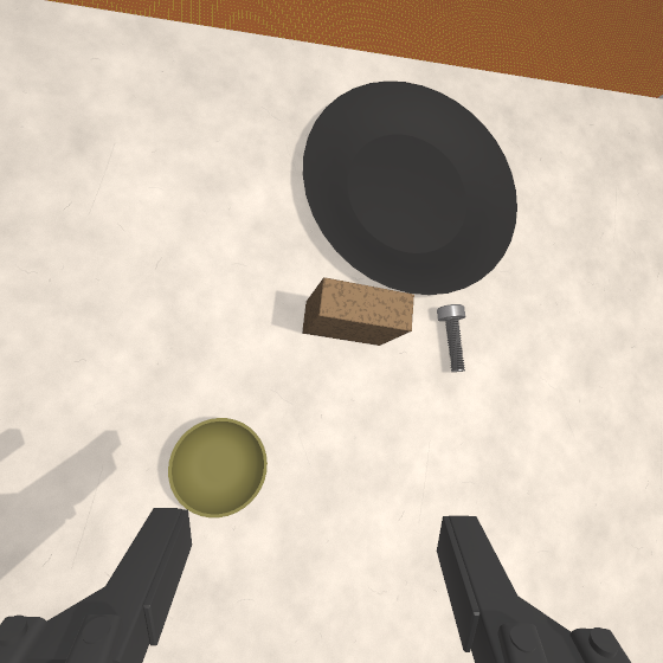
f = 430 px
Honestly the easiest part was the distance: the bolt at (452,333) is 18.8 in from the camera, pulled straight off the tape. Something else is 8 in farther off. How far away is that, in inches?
26.8 in.
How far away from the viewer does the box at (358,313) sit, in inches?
15.1 in.
